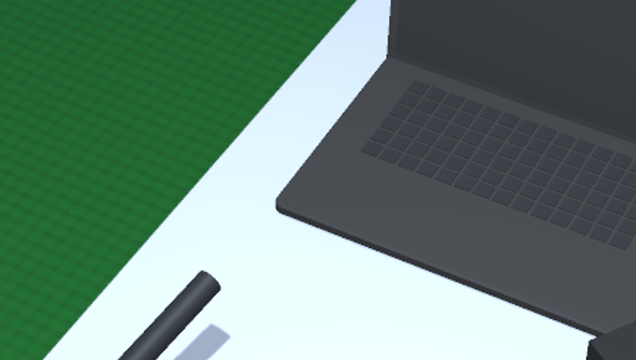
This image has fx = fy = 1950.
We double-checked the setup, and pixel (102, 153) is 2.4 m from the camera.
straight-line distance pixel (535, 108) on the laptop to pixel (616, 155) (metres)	0.08
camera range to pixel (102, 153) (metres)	2.4
